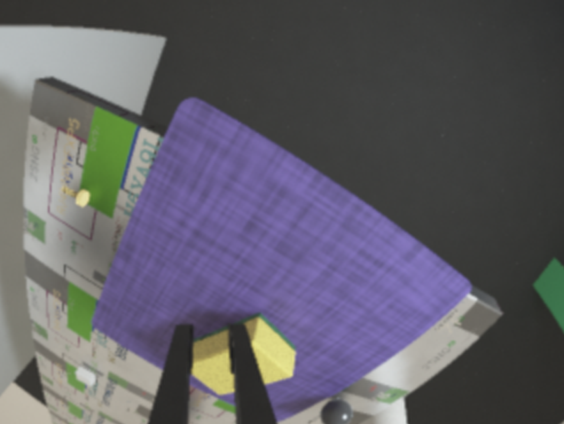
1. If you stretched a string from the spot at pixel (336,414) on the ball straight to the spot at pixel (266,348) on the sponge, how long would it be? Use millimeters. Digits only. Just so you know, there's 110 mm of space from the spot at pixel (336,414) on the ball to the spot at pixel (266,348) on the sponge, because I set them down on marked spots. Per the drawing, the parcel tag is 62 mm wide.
110
